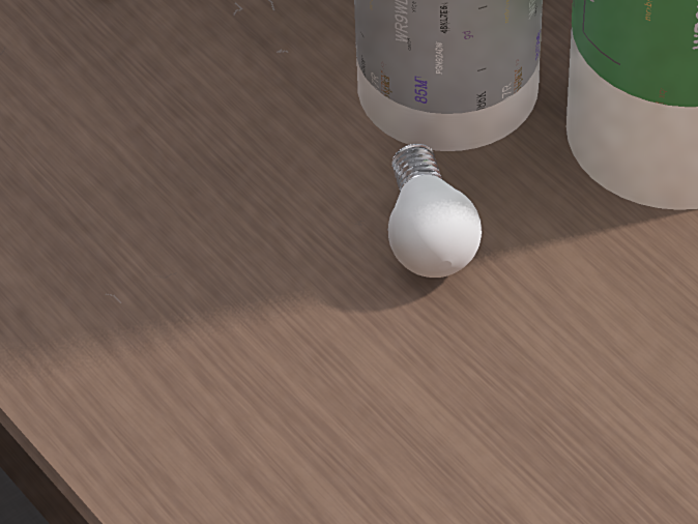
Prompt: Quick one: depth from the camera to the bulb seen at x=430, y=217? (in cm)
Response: 65.6

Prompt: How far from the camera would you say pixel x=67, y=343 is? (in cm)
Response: 66.2

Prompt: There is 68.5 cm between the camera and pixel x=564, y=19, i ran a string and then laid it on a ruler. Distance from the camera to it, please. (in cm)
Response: 68.5

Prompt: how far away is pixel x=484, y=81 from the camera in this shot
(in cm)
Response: 63.7

